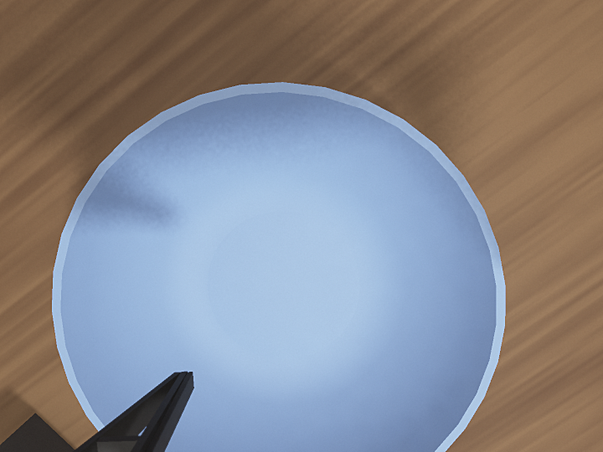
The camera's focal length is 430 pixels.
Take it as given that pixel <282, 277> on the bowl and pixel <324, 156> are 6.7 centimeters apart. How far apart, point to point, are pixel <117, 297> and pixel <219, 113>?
About 10 centimeters.
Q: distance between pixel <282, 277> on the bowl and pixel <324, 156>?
6.7 centimeters.
